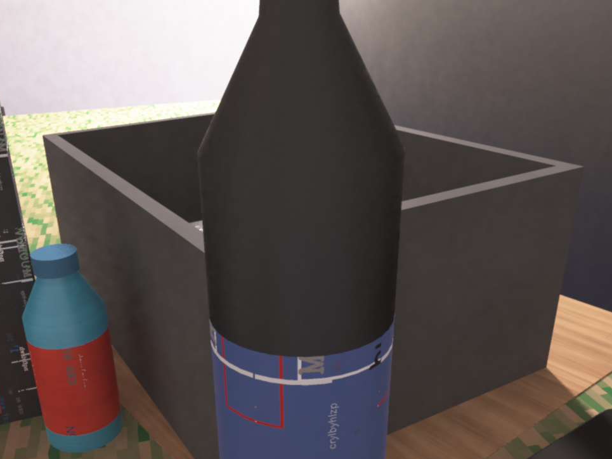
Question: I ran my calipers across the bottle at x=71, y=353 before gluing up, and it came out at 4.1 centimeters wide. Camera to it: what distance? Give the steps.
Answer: Actual size = 4.1 cm (given)
Endpoints: (29, 356), (110, 339)
Size in the image = sqrt((110 - 29)^2 + (356 - 339)^2) = 83 px
Focal length: about 630 px
Distance from the camera = focal length * actual size / size in the image = 630 * 4.1 / 83 = 31.1 cm
